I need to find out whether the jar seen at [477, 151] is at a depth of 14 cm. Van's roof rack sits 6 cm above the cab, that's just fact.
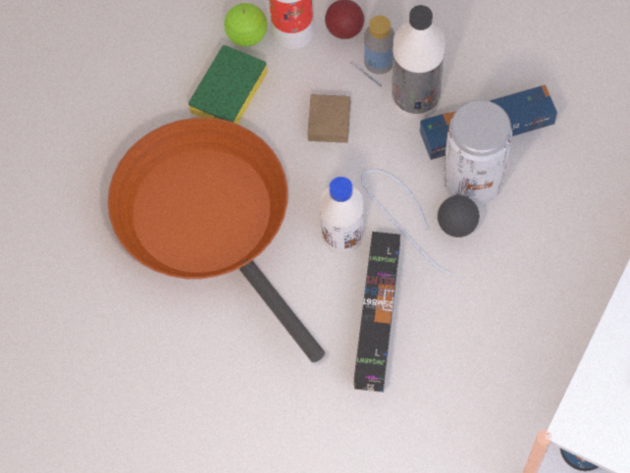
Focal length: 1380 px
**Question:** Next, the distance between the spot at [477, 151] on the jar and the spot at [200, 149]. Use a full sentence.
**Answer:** Measured point to point, the spot at [477, 151] on the jar and the spot at [200, 149] are 41 cm apart.

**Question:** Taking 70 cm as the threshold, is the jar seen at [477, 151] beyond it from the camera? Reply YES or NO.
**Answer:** YES

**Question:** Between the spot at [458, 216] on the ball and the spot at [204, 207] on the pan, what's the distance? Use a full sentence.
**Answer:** The vector from the spot at [458, 216] on the ball to the spot at [204, 207] on the pan has a length of 35 cm.

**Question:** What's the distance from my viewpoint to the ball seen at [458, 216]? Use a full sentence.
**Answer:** Seen from the camera, the ball seen at [458, 216] lies at a depth of 182 cm.

